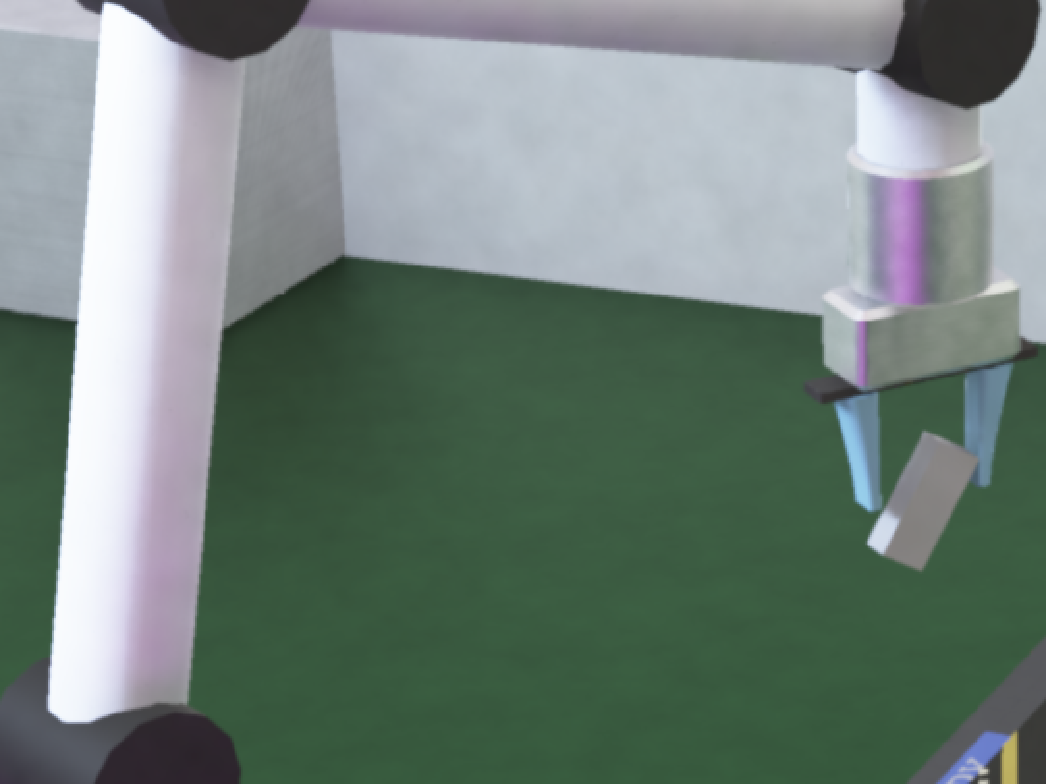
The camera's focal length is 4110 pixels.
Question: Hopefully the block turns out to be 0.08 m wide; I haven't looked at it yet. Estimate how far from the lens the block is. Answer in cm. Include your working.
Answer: True size ≈ 3.2 cm
Endpoints: (895, 487), (950, 515)
Apparent size = √((950 − 895)² + (515 − 487)²) = 62 px
Depth = focal length × true size / apparent size = 4110 × 3.2 / 62 = 212.1 cm
